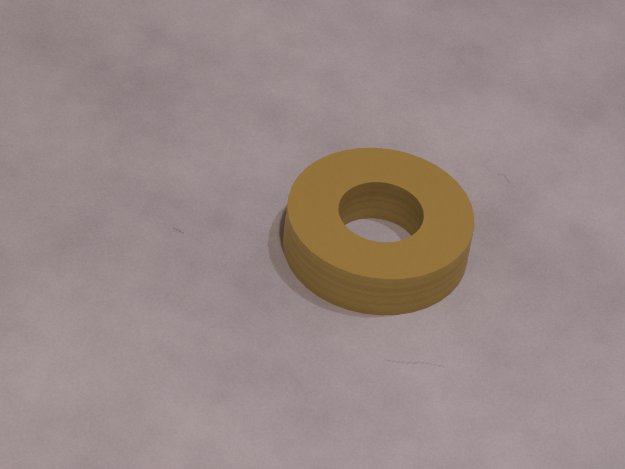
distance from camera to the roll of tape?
Roughly 38.6 inches from the viewpoint.
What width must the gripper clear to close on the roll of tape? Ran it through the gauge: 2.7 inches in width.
2.7 inches
